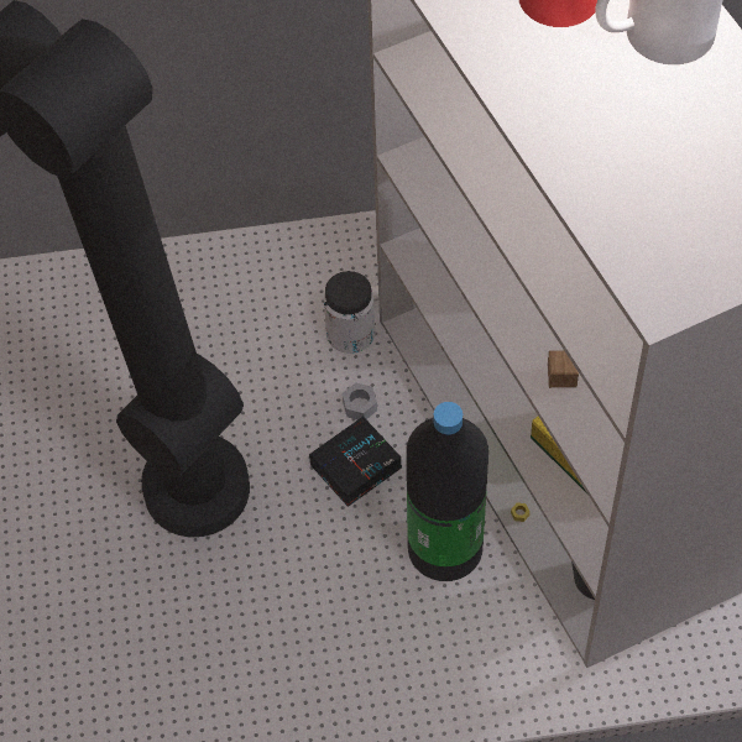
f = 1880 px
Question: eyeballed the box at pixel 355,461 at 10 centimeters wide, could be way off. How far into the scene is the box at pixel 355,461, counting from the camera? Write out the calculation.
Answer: Actual size ≈ 8.7 cm
Edges: (327, 481), (385, 439)
Apparent size = sqrt((385 - 327)^2 + (481 - 439)^2) = 72 px
Depth = focal length * actual size / apparent size = 1880 * 8.7 / 72 = 227.2 cm
